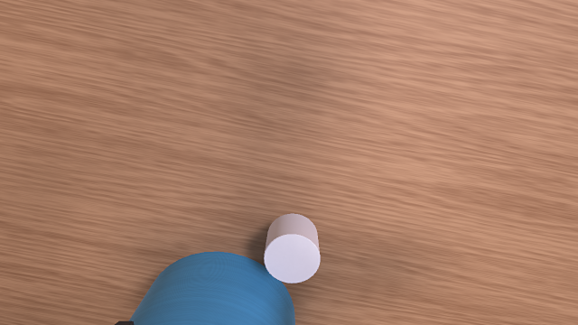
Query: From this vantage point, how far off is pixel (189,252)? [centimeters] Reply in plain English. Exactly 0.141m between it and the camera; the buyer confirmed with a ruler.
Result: 14.1 cm from the camera.
